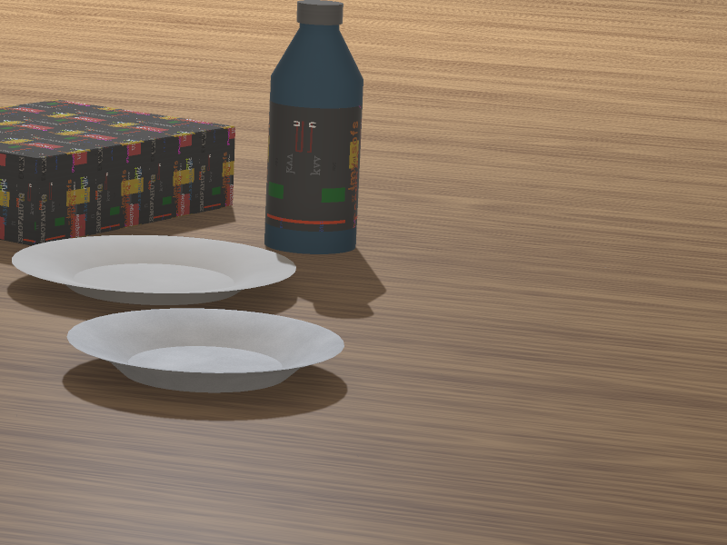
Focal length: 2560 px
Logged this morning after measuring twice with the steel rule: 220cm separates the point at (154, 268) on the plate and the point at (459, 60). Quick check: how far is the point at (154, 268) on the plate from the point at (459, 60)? 220cm
